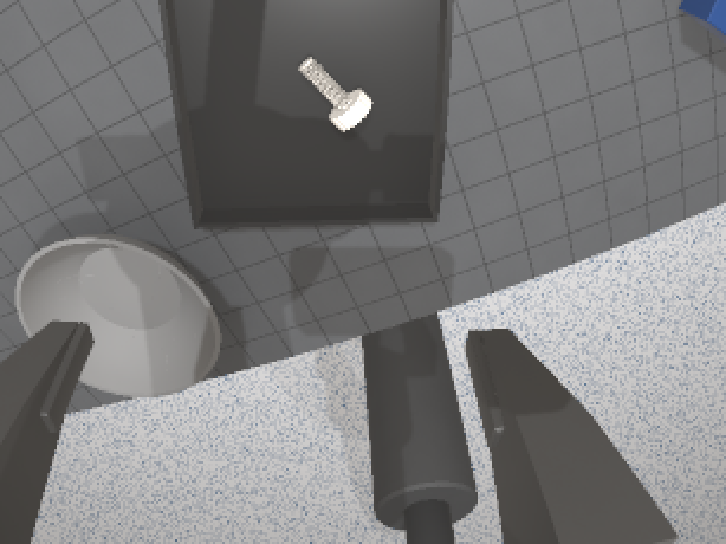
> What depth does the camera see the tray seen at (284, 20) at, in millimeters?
221 mm, roughly.
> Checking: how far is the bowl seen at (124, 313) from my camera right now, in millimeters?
Close to 315 mm.
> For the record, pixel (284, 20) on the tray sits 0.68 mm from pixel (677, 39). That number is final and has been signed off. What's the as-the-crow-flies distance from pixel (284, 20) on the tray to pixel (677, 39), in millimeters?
0.68 mm can't be right. It looks like about 197 mm.
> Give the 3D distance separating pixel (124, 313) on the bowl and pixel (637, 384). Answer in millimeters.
Close to 1428 mm.
